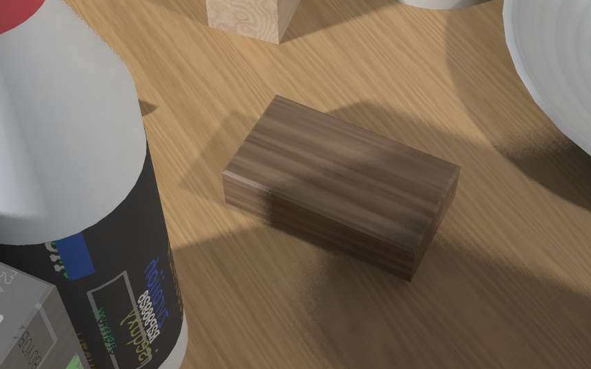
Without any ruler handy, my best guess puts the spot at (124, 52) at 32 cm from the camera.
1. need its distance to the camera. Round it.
40 cm
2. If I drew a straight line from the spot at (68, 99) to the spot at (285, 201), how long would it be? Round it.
13 cm
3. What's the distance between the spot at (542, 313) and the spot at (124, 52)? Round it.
19 cm
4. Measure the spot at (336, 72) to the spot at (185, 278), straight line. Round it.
11 cm
